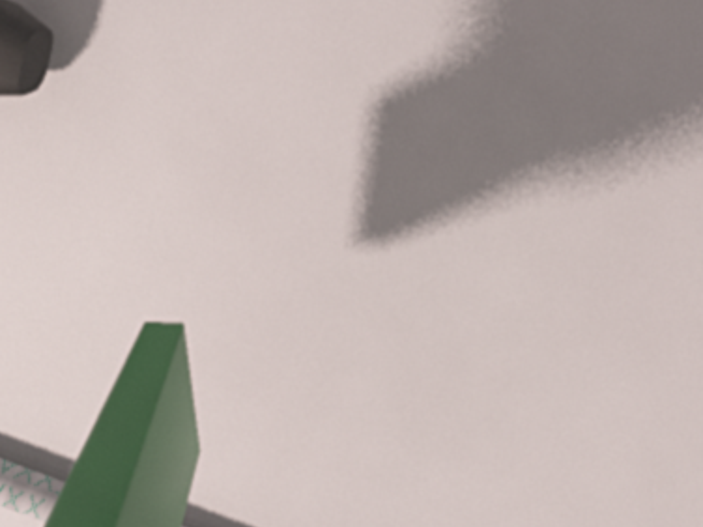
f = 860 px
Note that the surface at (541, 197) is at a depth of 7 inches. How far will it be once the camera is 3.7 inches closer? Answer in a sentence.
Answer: It works out to 3.3 inches.
